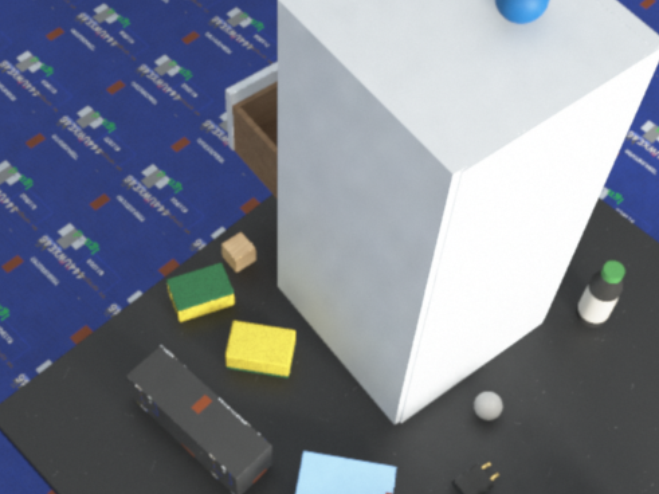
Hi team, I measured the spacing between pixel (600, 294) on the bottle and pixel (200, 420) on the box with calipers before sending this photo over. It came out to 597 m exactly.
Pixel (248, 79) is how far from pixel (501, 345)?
Approximately 528 millimetres.
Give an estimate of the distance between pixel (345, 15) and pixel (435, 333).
It's about 417 millimetres.
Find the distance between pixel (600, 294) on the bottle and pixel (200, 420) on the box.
It looks closer to 597 millimetres, so I'd double-check that 597 m.
